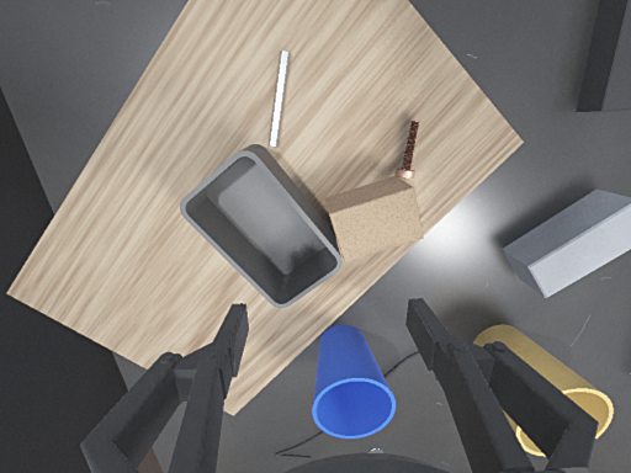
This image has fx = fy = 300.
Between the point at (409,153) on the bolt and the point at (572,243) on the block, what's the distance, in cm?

Around 15 centimetres

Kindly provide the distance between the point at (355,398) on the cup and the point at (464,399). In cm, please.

Around 21.2 centimetres

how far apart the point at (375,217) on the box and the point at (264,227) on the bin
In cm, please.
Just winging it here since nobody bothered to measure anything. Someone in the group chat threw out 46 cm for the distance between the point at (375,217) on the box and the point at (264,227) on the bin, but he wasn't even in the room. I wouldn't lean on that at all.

Around 9.9 centimetres

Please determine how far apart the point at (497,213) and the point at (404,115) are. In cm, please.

Around 12.4 centimetres

